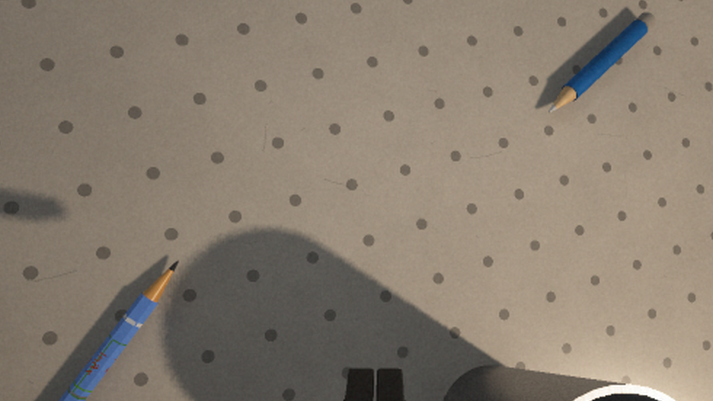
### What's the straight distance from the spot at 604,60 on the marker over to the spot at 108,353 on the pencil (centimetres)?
32.7 cm

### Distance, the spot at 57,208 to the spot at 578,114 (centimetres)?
30.3 cm

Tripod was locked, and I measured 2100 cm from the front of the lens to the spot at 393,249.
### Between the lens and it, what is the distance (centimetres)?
It looks closer to 28.7 cm, so I'd double-check that 2100 cm.

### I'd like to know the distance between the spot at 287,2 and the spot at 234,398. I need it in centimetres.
21.8 cm

